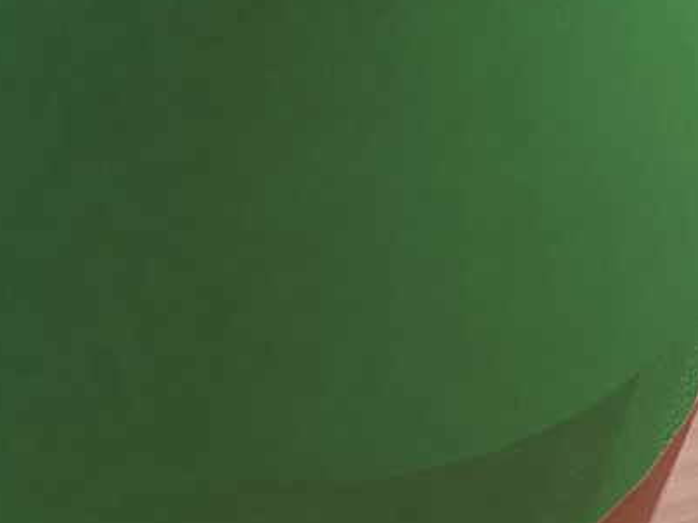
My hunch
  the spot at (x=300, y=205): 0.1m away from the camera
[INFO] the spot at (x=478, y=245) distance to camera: 0.27m
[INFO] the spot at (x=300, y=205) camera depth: 0.26m
